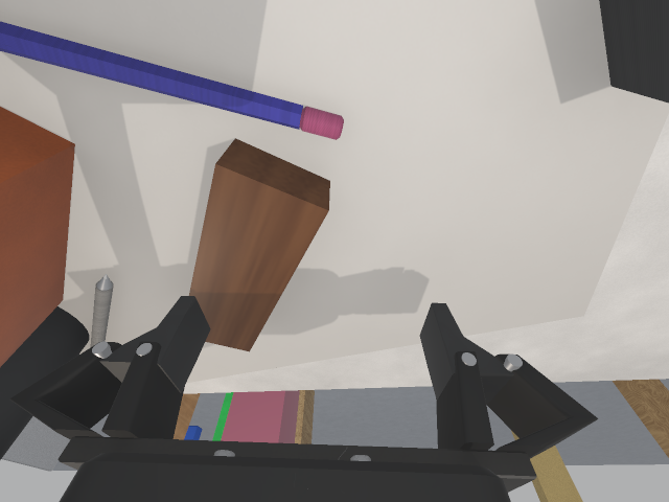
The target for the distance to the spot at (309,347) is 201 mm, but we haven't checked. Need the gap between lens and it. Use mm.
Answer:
approximately 192 mm
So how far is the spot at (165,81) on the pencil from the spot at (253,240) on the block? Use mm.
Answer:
approximately 53 mm
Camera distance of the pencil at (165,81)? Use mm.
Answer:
approximately 78 mm
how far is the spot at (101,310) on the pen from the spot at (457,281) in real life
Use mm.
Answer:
approximately 197 mm
